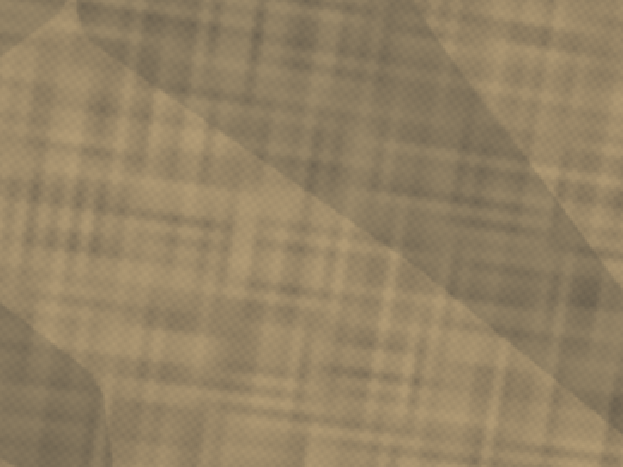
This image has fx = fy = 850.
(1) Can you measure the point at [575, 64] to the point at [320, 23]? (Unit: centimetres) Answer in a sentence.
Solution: My estimate is 3.2 cm.
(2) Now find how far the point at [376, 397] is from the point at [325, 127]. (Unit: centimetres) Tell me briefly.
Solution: Straight line: 3.4 cm.
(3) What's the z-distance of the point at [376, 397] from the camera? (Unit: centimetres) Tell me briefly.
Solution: Close to 10.4 cm.
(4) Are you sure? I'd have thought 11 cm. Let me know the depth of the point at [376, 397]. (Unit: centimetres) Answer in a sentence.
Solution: The point at [376, 397] sits about 10.4 cm away.
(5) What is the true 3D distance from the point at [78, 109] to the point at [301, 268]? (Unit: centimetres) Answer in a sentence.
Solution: That's roughly 3.2 cm.
